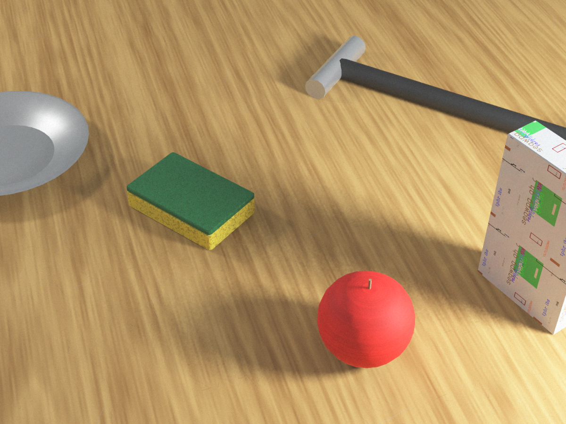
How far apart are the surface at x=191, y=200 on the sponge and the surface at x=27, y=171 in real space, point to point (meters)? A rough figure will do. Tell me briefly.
~0.2 meters

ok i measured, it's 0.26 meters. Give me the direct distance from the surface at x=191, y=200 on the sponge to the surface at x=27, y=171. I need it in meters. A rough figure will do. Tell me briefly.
0.26 meters

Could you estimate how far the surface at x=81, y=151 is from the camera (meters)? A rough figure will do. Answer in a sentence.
It's 1.33 meters away.

